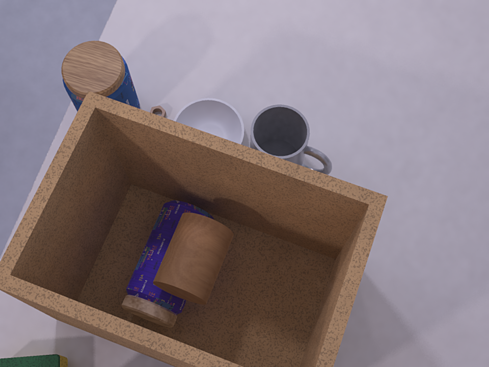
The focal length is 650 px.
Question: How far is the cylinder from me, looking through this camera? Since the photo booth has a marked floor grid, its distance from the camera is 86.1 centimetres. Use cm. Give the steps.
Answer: Distance = 86.1 cm (as stated)
So the depth is 86.1 cm.
